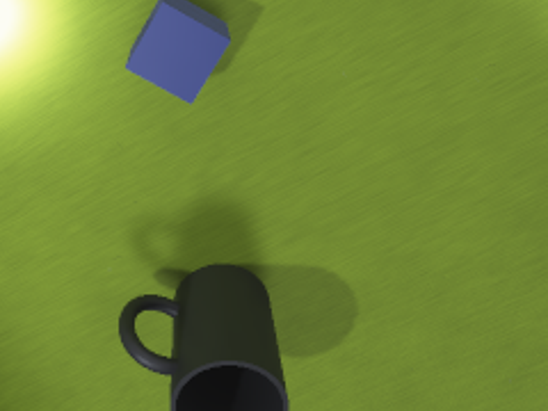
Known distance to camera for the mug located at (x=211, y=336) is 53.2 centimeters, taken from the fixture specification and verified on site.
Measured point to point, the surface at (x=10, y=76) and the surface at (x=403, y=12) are 30.9 centimeters apart.
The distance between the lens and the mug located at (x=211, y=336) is 53.2 centimeters.
